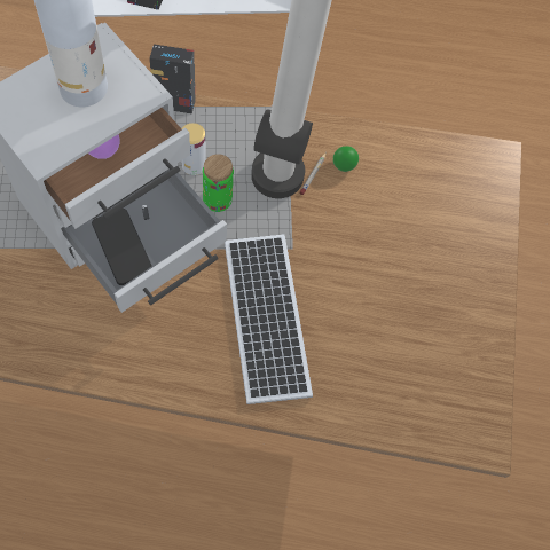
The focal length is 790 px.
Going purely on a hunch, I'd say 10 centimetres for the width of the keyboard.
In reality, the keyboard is 13 centimetres wide.
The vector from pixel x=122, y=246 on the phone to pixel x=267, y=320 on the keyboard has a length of 33 centimetres.
